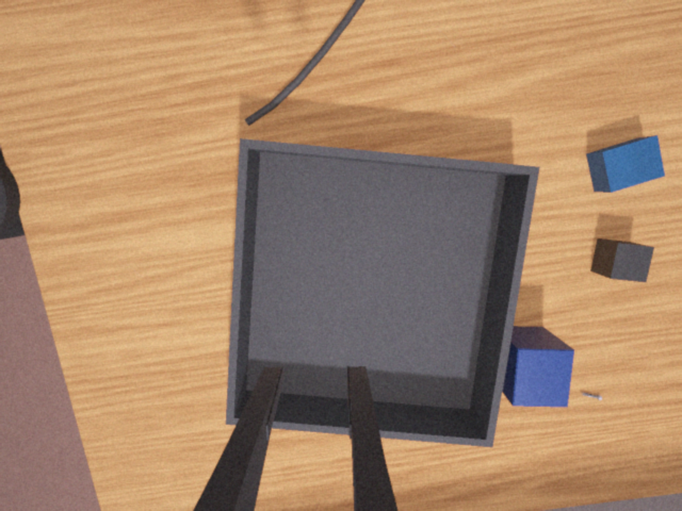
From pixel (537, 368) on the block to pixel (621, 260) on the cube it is 0.12 m.
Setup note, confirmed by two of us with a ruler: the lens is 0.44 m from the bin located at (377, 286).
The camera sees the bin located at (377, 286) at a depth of 0.44 m.
